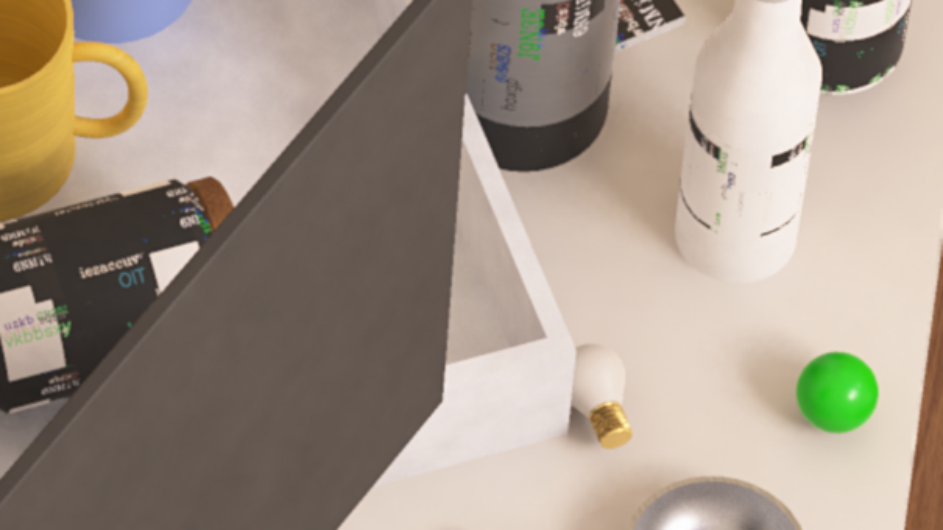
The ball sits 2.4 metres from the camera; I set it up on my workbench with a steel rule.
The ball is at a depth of 2.4 metres.
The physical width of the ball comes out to 0.03 metres.
